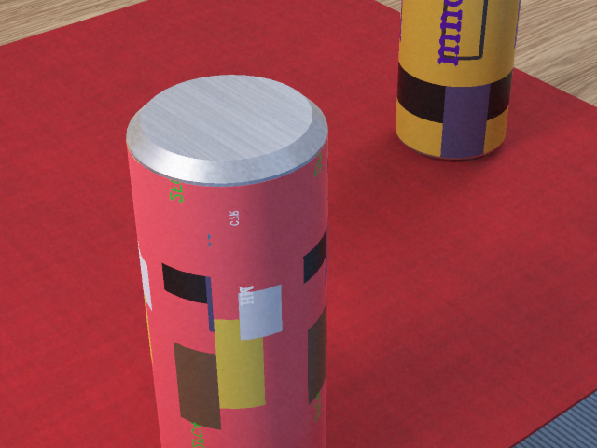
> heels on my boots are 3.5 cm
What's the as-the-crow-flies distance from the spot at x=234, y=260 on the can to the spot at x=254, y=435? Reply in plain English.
Around 6.4 cm.
